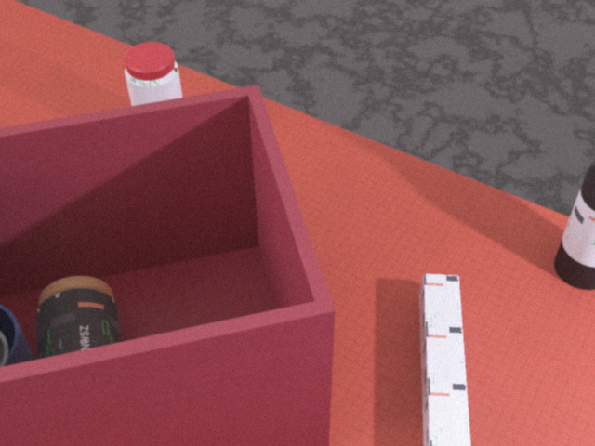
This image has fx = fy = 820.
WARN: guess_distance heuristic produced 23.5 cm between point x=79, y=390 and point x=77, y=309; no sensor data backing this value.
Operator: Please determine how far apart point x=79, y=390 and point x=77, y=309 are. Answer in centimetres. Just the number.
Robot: 18.8
